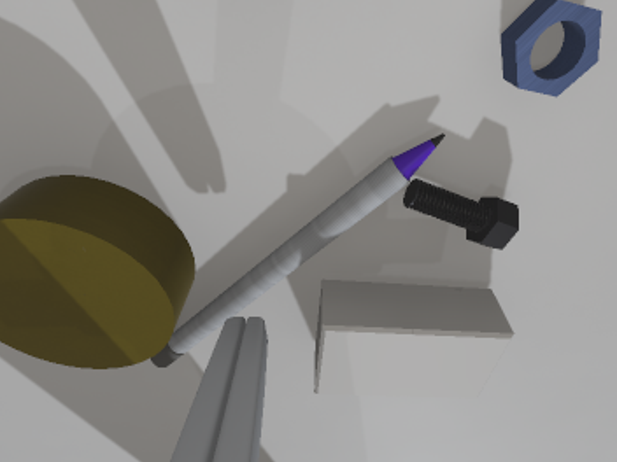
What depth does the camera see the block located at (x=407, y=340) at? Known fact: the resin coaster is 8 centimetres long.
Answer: 10.5 centimetres.
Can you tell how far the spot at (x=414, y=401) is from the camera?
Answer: 15.9 centimetres.
